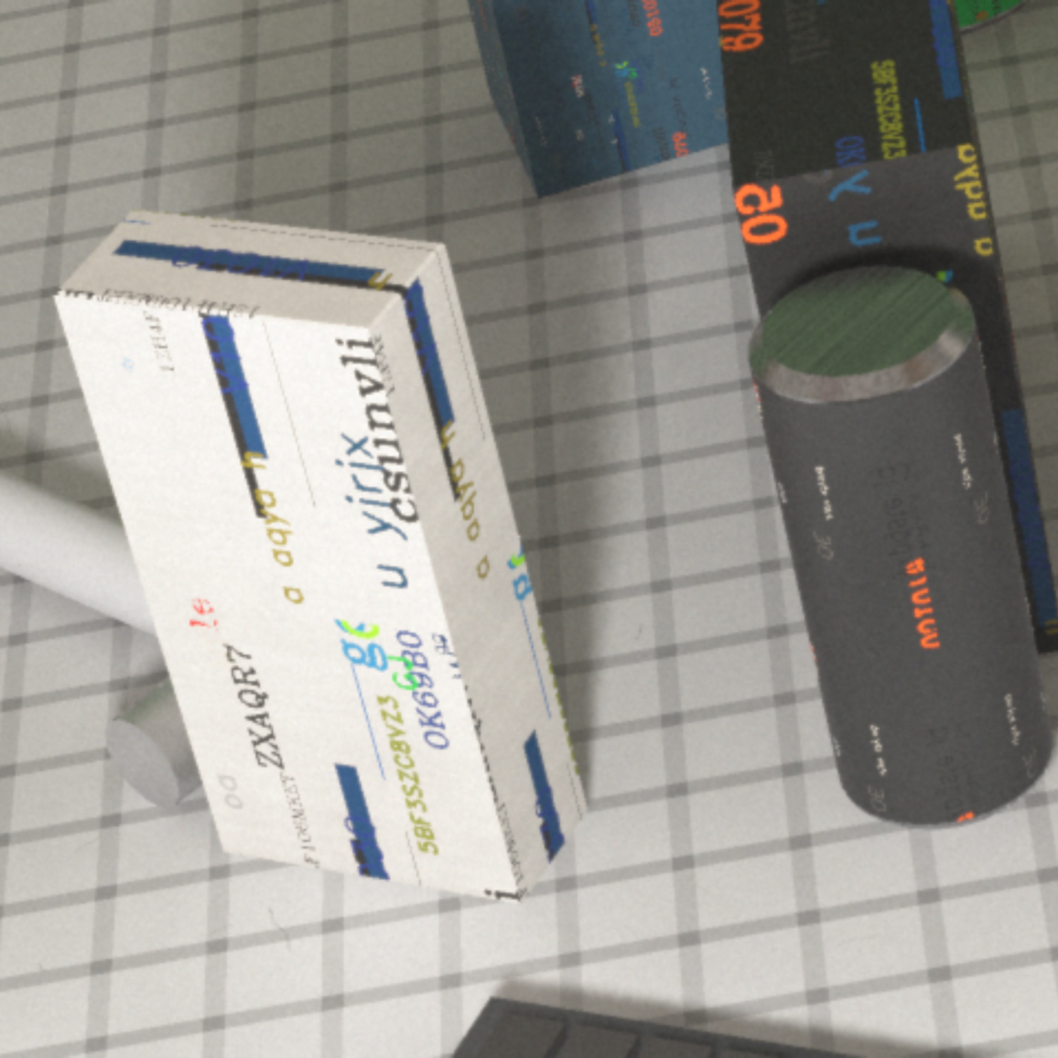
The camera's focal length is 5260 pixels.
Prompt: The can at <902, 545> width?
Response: That'd be about 5 cm.

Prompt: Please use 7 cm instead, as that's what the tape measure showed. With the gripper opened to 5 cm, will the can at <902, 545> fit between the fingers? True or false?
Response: False.

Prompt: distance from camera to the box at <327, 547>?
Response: 165 cm.

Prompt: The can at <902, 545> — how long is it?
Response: 19 cm end to end.

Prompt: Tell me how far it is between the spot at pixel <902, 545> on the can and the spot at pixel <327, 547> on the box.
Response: It comes to 18 cm.

